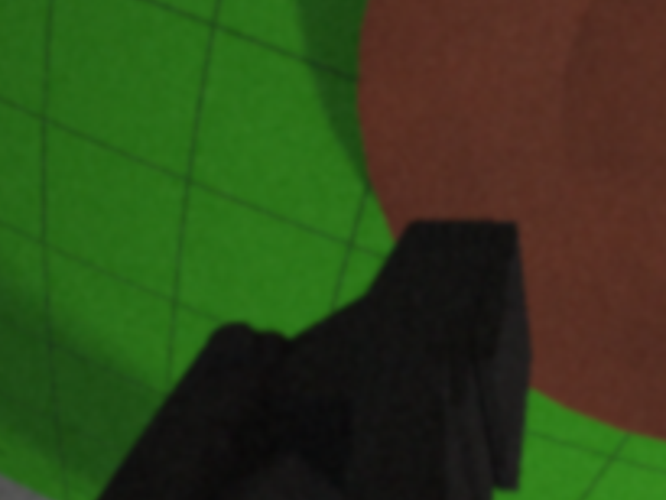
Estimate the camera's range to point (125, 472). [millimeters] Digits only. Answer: 65
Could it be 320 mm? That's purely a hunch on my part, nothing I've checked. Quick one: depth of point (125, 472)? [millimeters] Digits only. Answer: 65
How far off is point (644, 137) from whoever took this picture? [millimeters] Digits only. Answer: 191
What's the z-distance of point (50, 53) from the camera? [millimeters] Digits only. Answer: 238
